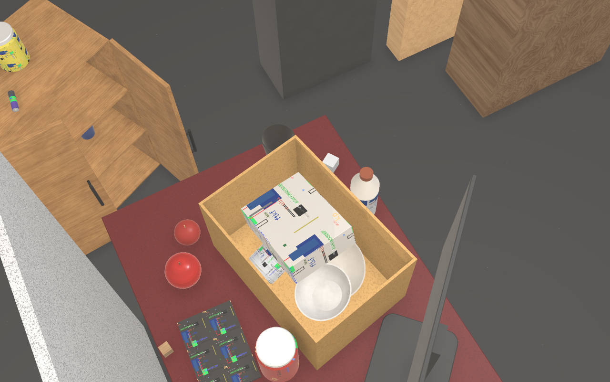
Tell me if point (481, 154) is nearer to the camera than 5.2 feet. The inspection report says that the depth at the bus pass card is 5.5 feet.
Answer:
No.
